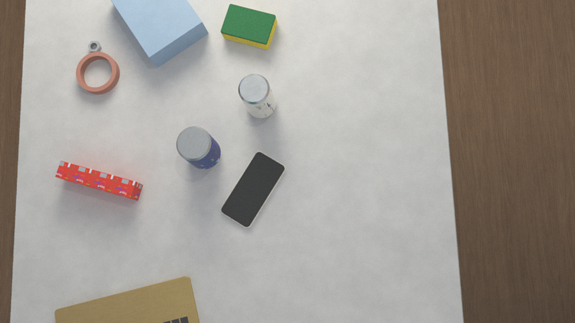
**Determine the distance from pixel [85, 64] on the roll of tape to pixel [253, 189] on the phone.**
around 49 cm

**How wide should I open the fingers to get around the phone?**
around 8 cm

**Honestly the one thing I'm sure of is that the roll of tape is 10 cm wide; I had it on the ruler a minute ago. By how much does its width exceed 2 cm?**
8 cm

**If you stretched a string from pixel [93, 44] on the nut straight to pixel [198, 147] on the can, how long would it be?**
around 40 cm

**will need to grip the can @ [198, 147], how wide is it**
around 7 cm

